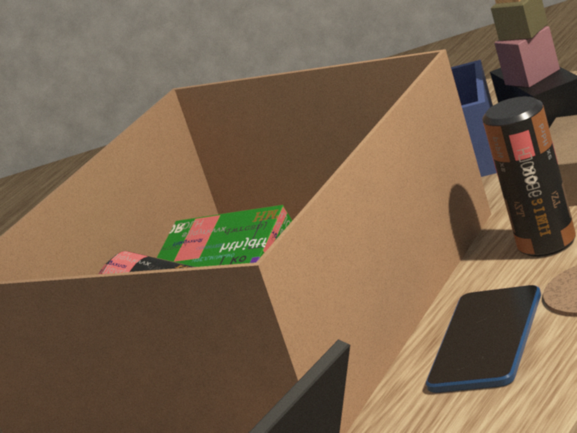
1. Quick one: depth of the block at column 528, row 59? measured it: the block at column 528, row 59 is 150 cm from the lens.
150 cm
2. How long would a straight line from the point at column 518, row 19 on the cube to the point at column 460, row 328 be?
38.1 cm
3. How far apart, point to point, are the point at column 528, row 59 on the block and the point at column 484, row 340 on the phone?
38.7 cm
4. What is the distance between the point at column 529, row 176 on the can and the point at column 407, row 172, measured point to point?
10.3 cm
